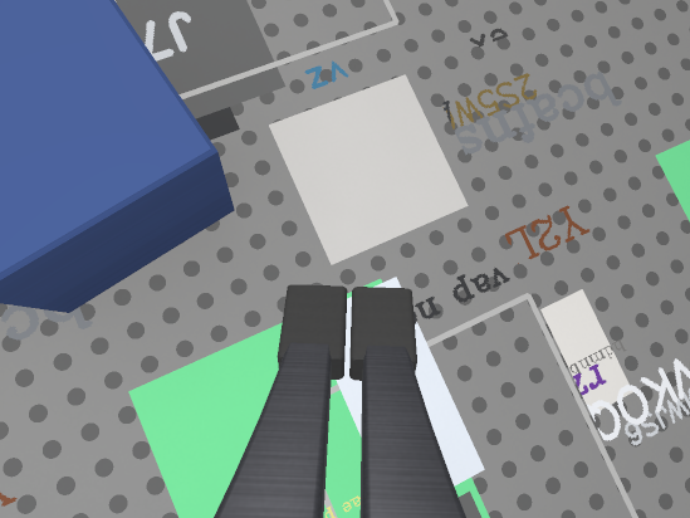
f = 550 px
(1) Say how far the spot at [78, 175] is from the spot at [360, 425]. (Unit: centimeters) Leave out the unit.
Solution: 9
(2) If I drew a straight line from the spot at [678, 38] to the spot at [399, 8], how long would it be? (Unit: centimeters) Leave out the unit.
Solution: 9
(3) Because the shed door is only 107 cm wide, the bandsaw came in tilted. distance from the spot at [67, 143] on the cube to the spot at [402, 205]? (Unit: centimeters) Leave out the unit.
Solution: 8
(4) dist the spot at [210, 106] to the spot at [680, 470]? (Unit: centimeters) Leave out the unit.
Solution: 16
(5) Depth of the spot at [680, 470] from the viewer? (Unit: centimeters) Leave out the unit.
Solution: 15
